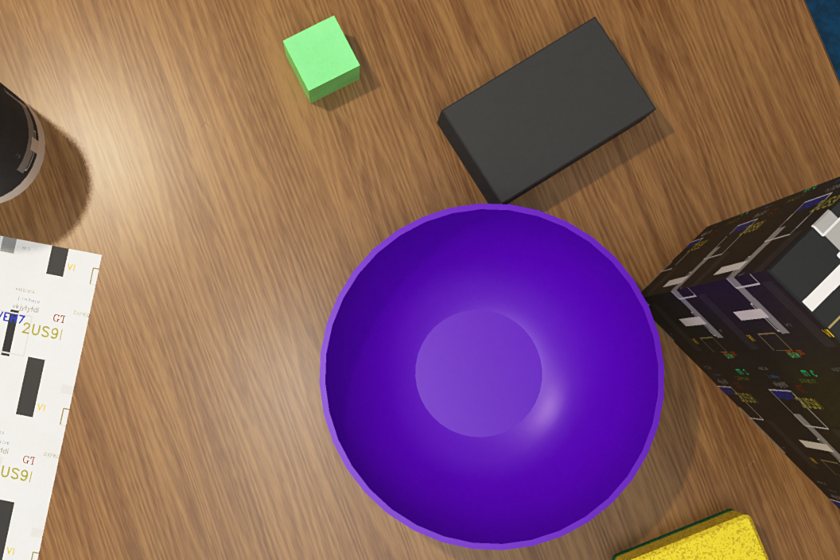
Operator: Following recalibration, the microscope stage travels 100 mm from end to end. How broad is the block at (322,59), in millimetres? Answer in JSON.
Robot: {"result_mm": 34}
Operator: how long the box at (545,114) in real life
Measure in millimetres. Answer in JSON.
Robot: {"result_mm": 104}
